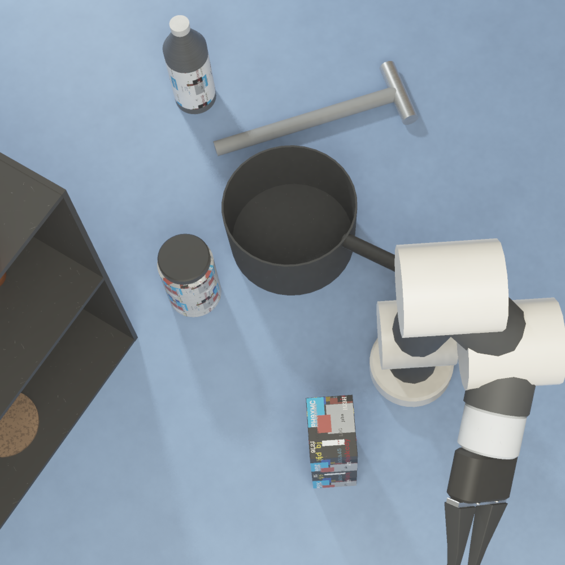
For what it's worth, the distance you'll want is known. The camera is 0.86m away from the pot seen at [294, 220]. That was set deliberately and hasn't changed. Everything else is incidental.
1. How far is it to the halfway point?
That comes to 0.43m.
